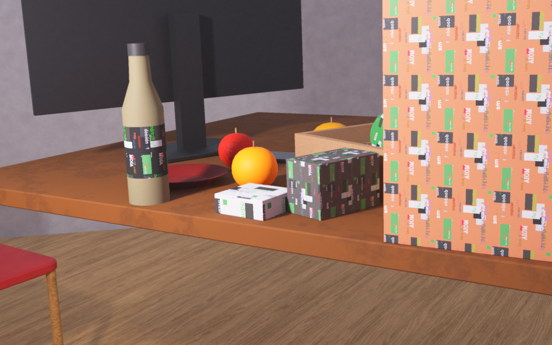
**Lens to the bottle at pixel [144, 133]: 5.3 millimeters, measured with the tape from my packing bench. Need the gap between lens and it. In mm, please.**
5.3 millimeters can't be right. It looks like about 984 millimeters.

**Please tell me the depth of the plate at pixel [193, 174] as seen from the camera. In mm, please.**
1183 millimeters

